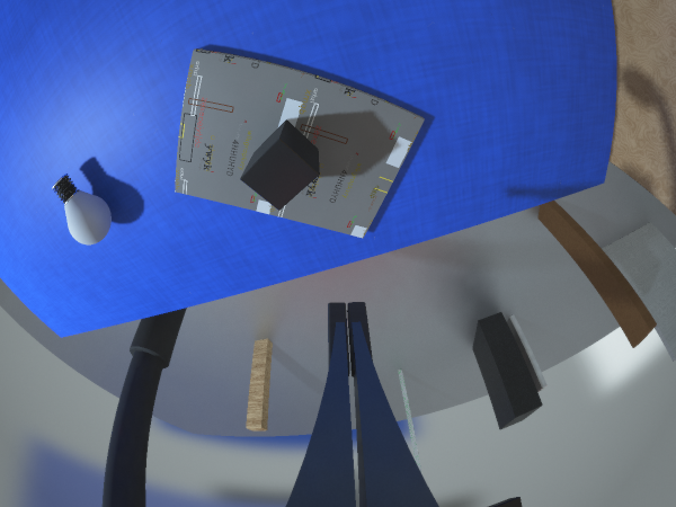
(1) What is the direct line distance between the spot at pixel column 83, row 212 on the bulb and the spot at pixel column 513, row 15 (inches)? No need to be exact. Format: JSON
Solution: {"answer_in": 18}
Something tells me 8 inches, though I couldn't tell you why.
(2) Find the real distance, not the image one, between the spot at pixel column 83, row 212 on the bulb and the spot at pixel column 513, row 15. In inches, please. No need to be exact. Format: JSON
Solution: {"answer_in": 18}
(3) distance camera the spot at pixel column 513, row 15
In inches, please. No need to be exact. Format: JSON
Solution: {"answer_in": 6}
